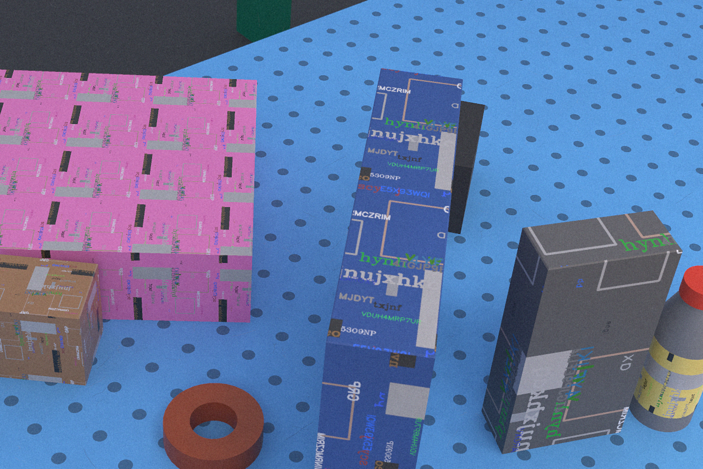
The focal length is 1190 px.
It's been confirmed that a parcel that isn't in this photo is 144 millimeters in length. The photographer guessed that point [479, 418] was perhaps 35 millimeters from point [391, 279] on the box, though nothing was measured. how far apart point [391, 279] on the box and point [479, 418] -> Approximately 231 millimeters.
